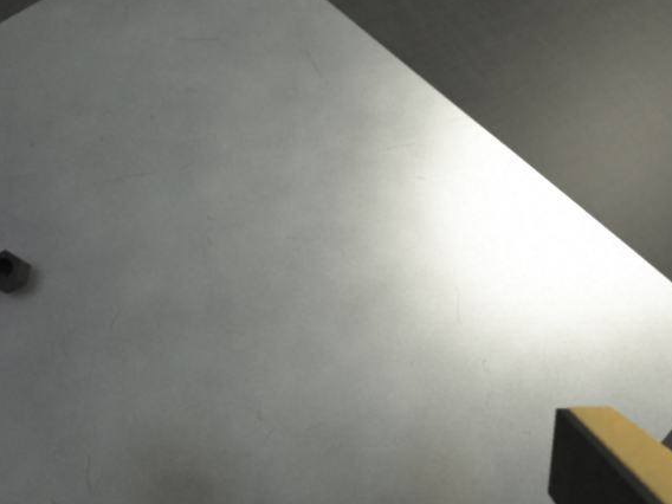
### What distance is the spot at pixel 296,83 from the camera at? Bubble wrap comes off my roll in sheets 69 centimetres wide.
20.9 centimetres.

